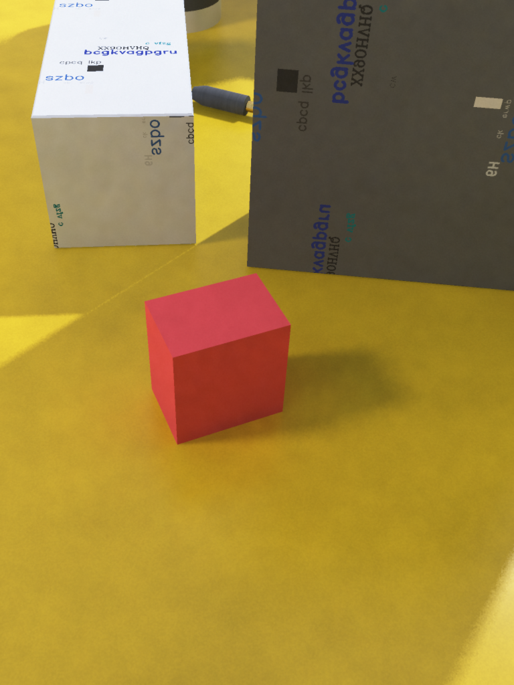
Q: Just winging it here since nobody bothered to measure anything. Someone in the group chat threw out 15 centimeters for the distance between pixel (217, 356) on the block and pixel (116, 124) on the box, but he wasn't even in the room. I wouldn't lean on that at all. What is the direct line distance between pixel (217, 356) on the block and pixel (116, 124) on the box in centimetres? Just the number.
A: 12.2
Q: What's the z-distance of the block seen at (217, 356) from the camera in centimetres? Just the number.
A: 26.7
